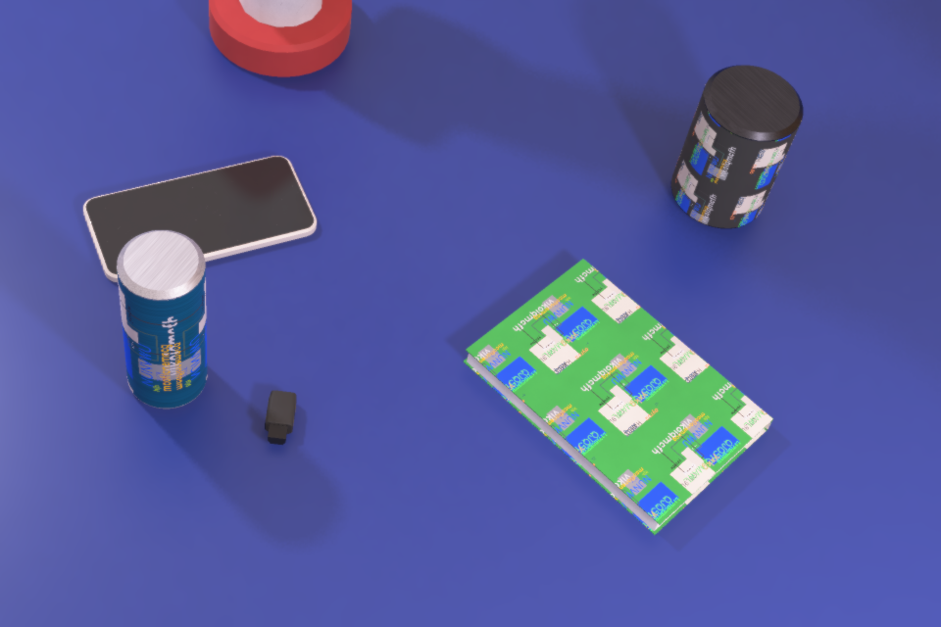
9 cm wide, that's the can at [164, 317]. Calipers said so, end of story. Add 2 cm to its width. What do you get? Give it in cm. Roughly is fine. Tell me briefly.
Going by the figure you gave, it's 11 cm.
